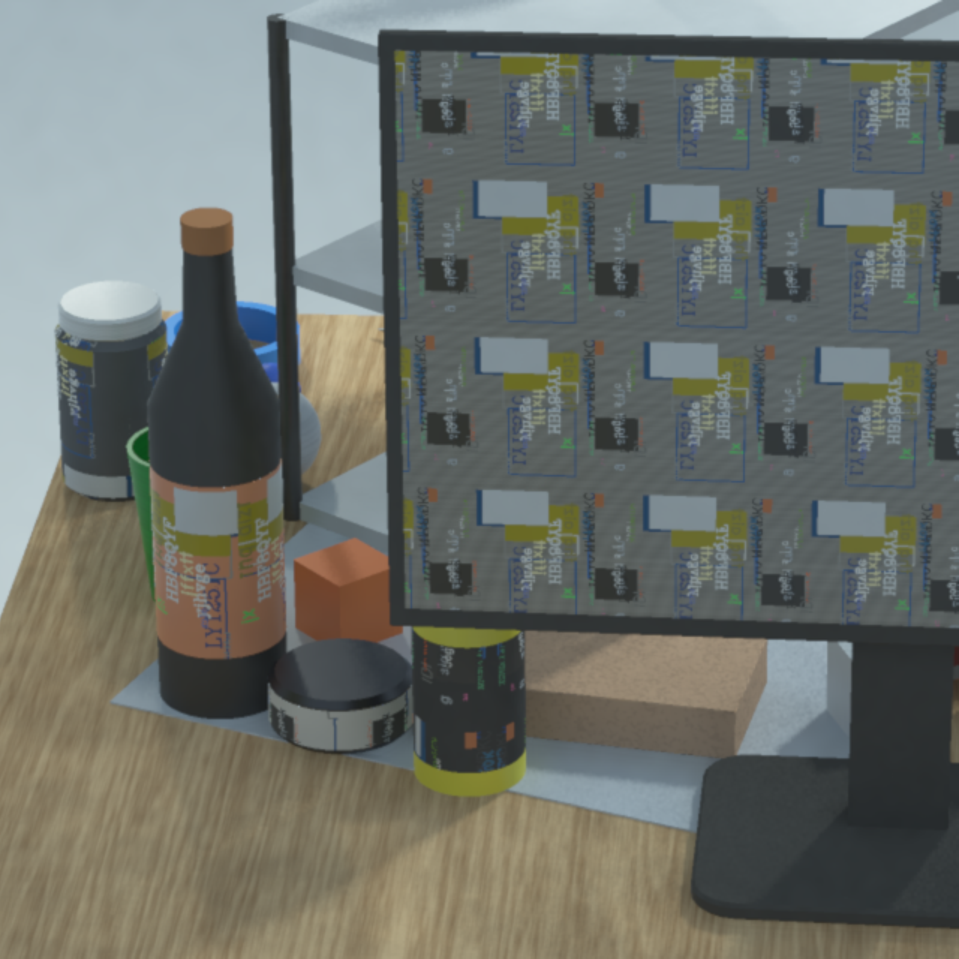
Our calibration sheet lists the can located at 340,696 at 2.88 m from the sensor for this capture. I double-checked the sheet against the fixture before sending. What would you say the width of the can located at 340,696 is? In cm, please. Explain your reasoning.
Depth: about 288.0 cm, as given
Endpoints: (268, 696), (411, 696)
Size in pixels = 411 - 268 = 143 px
Focal length: about 5010 px
Real size = depth * size in pixels / focal length = 288.0 * 143 / 5010 = 8.2 cm
